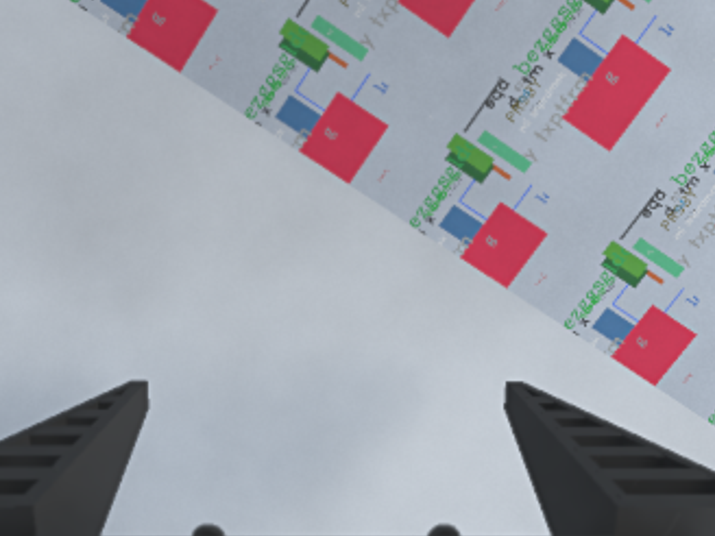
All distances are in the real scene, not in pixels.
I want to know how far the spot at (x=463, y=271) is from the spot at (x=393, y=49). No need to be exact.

6 centimetres

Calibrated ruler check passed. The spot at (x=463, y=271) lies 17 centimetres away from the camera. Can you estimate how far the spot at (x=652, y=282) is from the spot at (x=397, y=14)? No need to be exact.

10 centimetres

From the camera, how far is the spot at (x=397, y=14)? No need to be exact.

15 centimetres

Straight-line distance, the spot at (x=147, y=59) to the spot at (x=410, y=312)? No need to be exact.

10 centimetres

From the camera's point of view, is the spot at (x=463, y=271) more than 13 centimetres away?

yes

